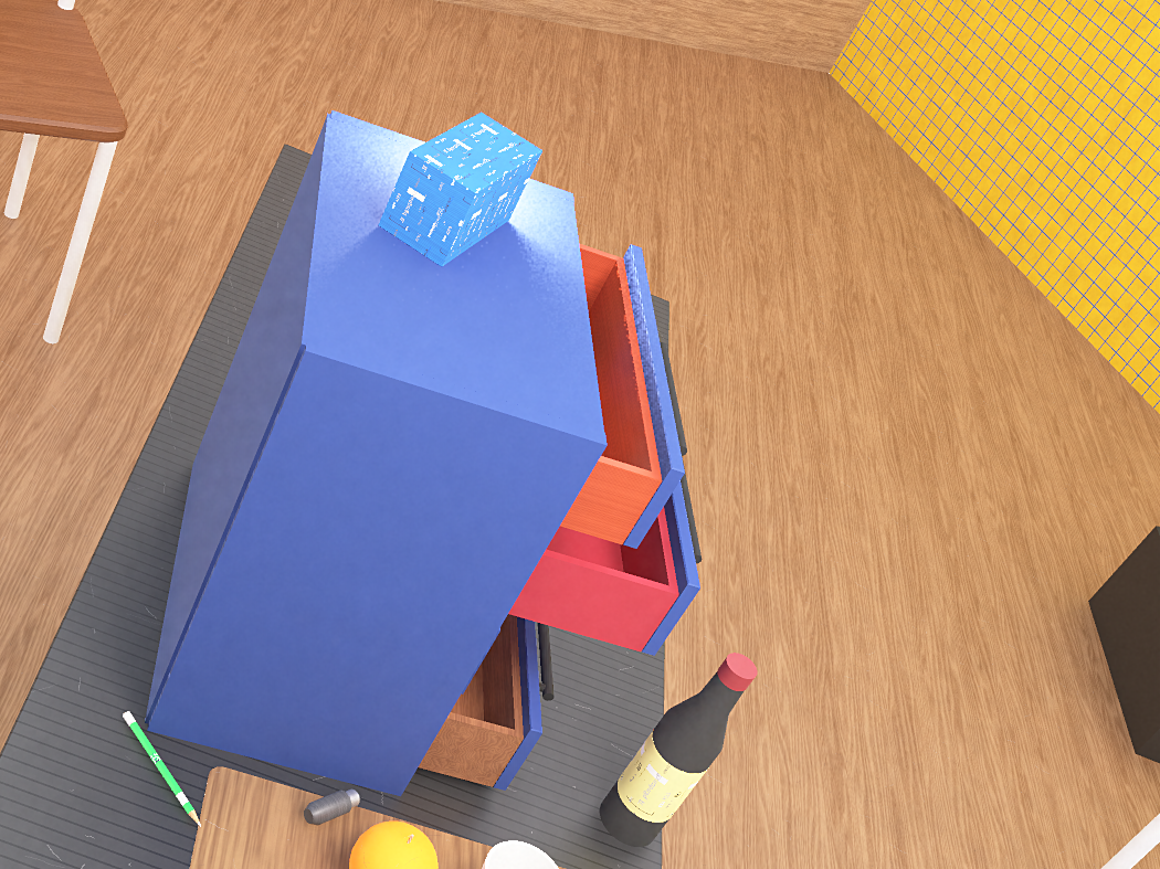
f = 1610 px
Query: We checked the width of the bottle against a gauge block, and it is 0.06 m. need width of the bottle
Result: 0.06 m
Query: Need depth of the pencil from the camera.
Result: Approx. 1.43 m
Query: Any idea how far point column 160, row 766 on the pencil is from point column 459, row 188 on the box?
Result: Approx. 0.57 m
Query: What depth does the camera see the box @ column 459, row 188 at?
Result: Approx. 1.33 m
